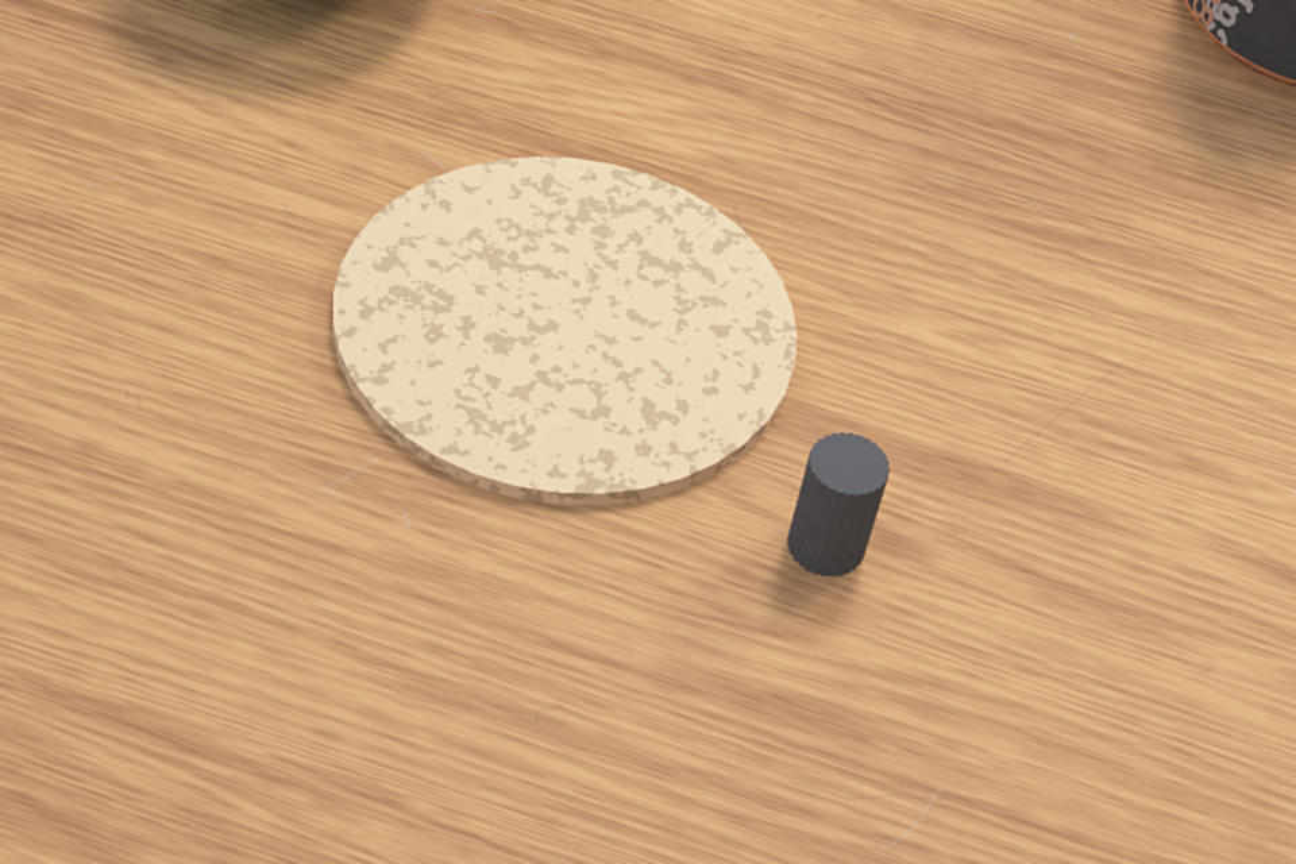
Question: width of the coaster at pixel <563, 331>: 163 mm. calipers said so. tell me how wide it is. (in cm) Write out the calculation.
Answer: True span ≈ 16.3 cm (your figure)
Answer: 16.3 cm
